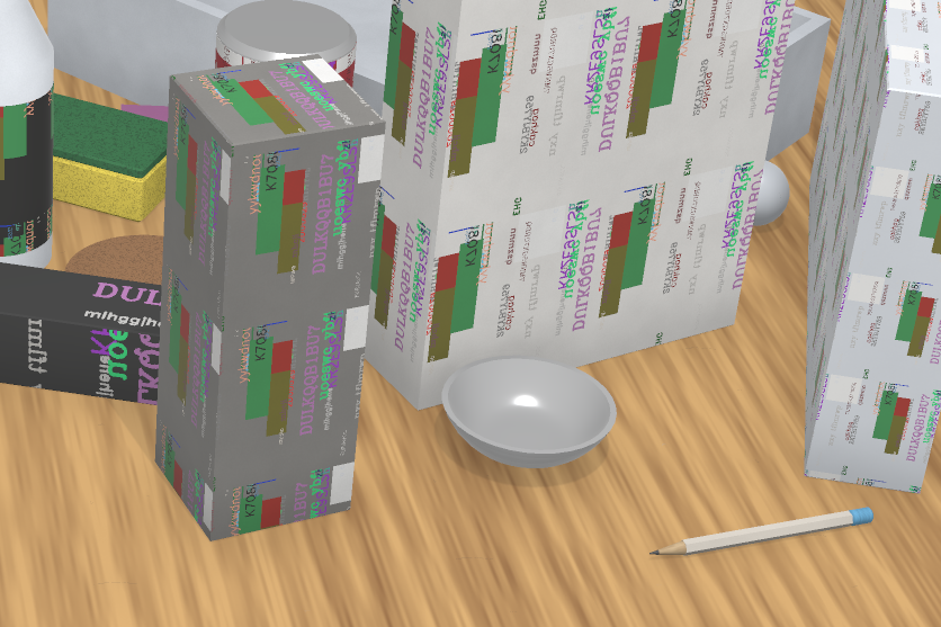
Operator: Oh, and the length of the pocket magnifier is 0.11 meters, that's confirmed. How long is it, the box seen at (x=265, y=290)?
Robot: Probably 0.212 meters.
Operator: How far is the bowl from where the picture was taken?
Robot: I'd say 1.228 meters.
